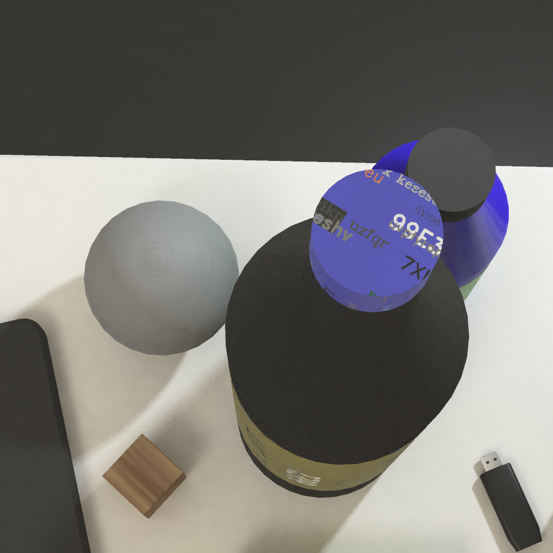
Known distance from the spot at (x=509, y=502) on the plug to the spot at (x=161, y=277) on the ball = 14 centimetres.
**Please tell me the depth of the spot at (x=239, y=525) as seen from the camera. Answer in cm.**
44.7 centimetres

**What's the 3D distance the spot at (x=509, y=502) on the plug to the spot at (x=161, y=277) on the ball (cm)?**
14 centimetres

